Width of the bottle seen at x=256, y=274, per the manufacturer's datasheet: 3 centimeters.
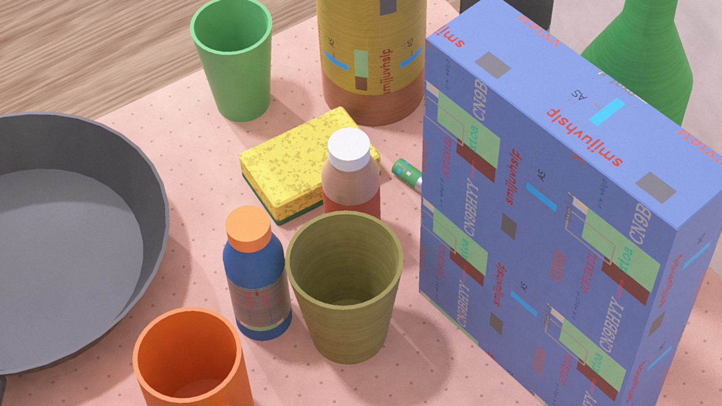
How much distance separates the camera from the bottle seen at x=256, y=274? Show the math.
Physical span = 3.0 cm (as stated)
Opposite edges: (227, 278), (285, 267)
Span in the image = sqrt((285 - 227)^2 + (278 - 267)^2) = 59 px
Focal length ≈ 1200 px
Distance = focal length * physical span / span in the image = 1200 * 3.0 / 59 = 61.0 cm
